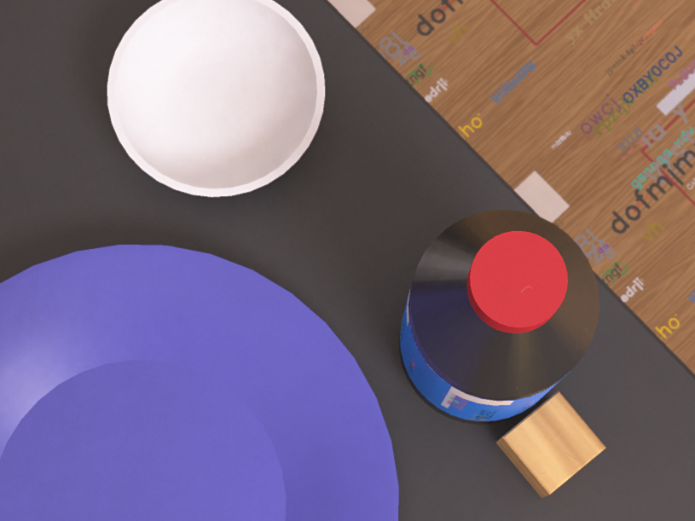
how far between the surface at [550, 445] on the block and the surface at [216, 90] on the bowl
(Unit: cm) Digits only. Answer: 19
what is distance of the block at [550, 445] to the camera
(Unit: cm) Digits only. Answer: 69
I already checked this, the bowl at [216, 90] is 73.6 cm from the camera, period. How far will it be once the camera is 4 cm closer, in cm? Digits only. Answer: 69.6
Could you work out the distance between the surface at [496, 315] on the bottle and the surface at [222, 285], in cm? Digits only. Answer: 16.7
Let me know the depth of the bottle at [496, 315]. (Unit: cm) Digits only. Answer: 57.2
